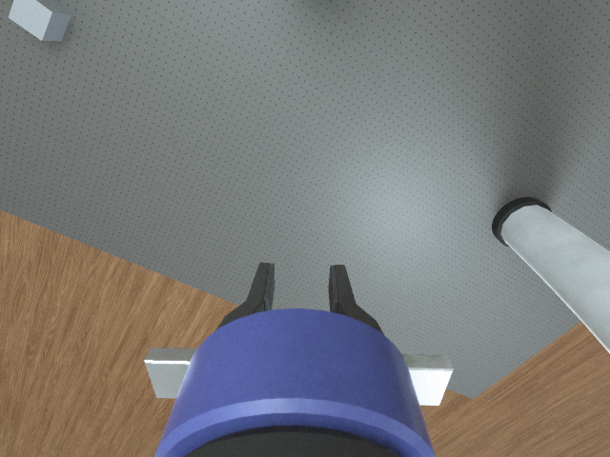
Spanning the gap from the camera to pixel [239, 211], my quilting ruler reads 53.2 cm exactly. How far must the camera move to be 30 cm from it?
23.2 cm

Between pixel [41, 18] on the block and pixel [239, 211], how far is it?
32.9 cm

